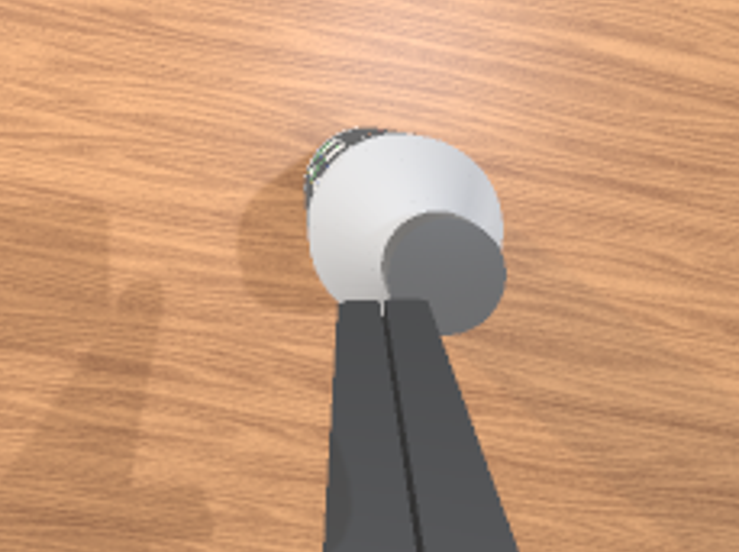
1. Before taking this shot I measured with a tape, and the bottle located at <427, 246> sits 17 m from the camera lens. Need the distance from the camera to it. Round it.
Roughly 17 cm. The 17 m figure must have the wrong number or unit.
